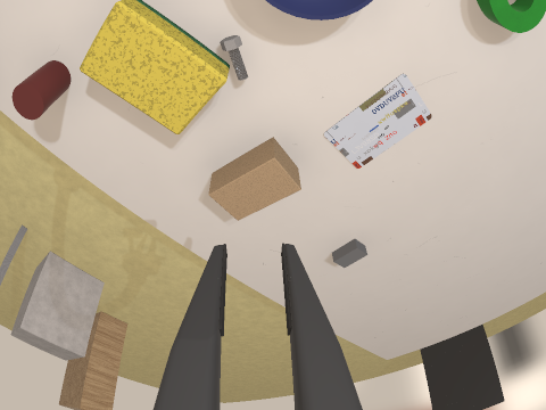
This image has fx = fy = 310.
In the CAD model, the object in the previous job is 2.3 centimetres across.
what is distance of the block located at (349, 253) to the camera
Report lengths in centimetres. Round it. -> 35
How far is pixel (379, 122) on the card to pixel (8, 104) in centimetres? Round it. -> 34
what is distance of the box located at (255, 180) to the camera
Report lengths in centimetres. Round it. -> 25
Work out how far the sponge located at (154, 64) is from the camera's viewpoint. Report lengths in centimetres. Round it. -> 17
